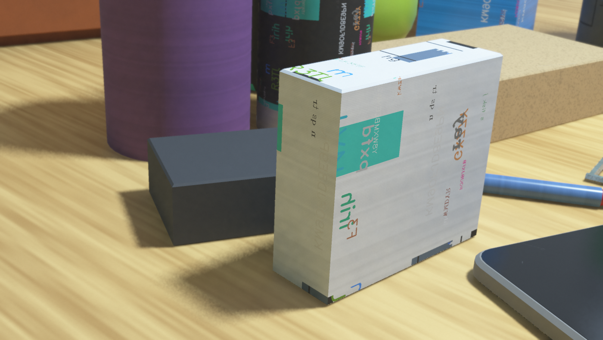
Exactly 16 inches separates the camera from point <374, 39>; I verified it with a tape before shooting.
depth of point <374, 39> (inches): 16
